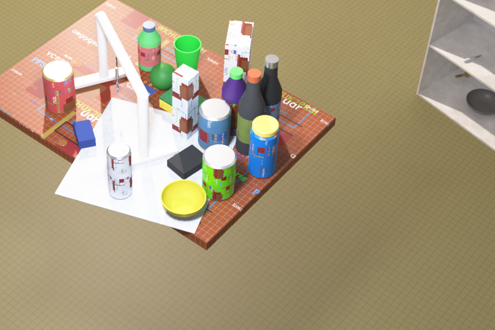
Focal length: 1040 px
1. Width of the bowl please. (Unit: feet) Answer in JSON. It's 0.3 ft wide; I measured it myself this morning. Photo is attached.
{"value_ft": 0.3}
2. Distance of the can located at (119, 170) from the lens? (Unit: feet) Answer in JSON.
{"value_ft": 6.7}
